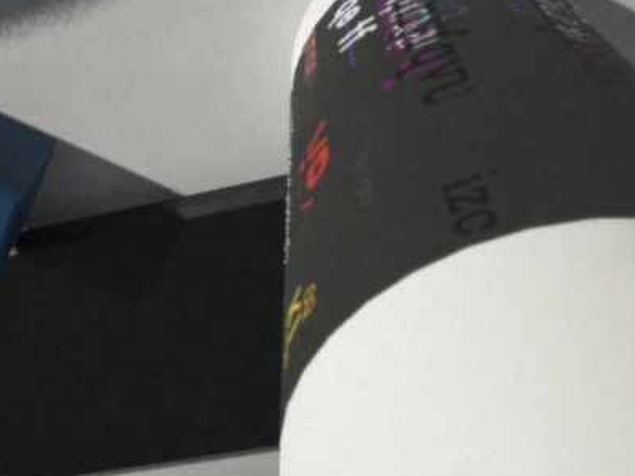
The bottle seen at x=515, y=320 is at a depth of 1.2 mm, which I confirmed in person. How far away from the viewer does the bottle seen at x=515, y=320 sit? 1.2 mm can't be right. It looks like about 48 mm.
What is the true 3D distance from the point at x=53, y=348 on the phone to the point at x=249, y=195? about 61 mm
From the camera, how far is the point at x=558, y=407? about 42 mm
